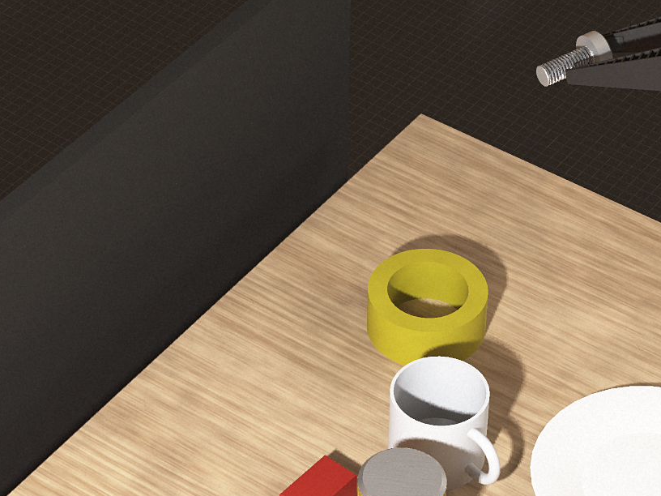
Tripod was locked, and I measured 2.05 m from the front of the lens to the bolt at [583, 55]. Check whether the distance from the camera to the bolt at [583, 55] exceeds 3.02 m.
No
